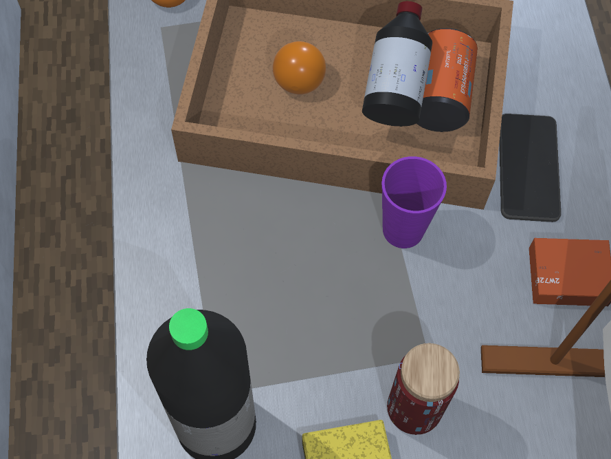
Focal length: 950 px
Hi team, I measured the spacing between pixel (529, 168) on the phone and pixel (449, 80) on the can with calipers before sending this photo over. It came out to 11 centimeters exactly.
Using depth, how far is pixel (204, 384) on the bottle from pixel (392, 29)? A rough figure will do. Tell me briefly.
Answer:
Straight line: 39 centimeters.
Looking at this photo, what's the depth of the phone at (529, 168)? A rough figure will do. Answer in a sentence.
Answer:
The camera is 87 centimeters from the phone at (529, 168).
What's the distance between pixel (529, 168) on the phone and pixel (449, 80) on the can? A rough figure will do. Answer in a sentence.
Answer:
I'll go with the given 11 centimeters.
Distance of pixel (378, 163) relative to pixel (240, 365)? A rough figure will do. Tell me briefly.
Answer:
28 centimeters
